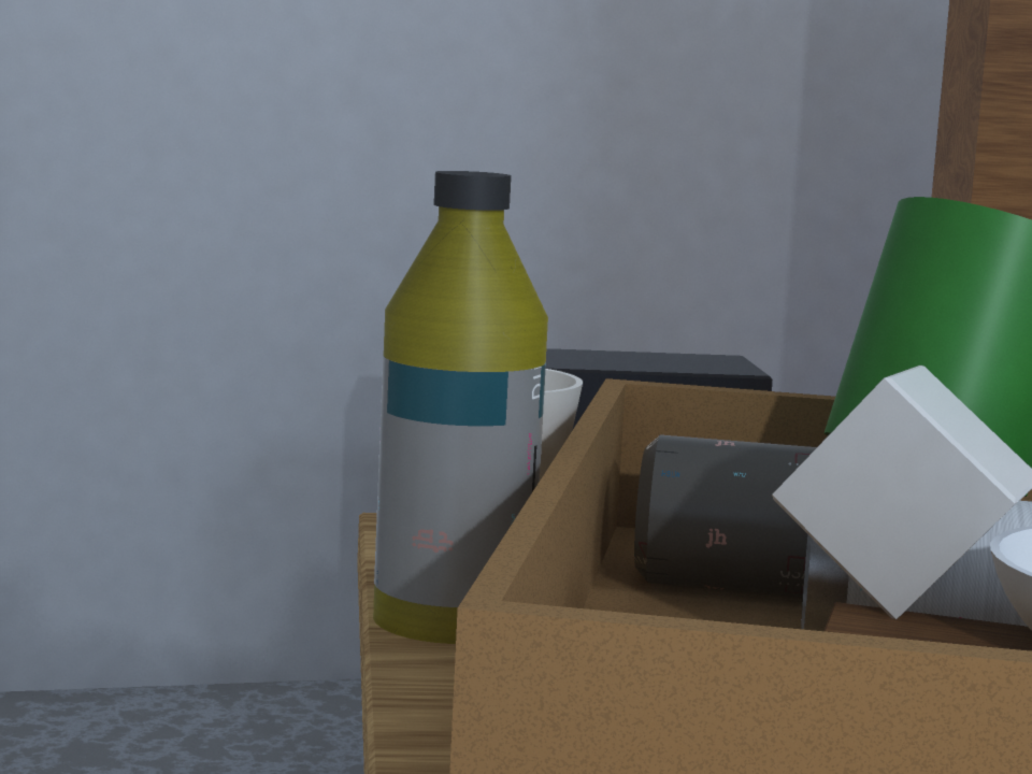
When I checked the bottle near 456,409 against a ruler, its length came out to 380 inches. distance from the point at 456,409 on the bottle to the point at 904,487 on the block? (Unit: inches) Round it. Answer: About 7 inches, straight-line.
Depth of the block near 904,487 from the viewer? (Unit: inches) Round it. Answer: Somewhere near 24 inches.
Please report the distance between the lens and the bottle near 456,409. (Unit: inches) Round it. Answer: 27 inches.
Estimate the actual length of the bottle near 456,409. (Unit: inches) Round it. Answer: About 7 inches, going by the photo. Is 380 inches a typo?
